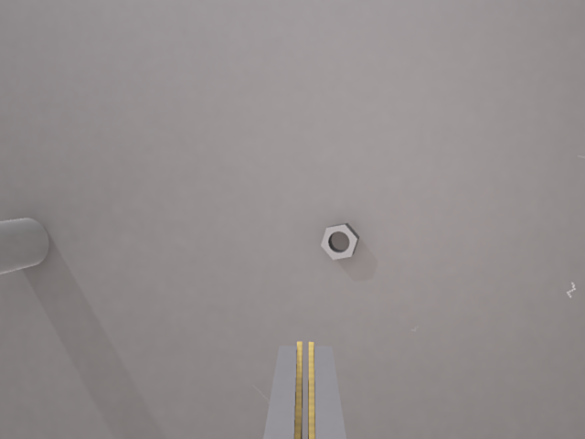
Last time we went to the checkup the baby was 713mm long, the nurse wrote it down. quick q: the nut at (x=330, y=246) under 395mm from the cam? Yes.
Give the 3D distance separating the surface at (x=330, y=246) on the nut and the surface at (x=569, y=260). 111mm.
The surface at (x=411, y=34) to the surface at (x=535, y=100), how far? 64mm.
